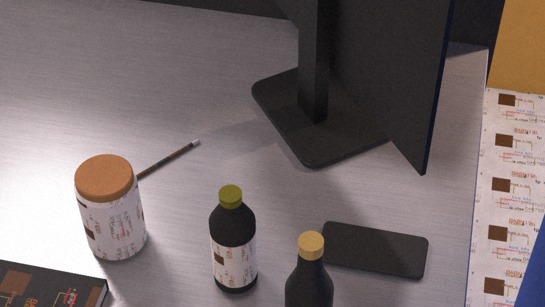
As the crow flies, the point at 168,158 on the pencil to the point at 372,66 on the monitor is 36.7 centimeters.
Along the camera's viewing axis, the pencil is 143.5 centimeters out.
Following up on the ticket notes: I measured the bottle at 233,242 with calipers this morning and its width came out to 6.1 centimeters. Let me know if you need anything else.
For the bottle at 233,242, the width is 6.1 centimeters.
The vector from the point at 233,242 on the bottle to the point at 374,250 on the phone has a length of 24.1 centimeters.
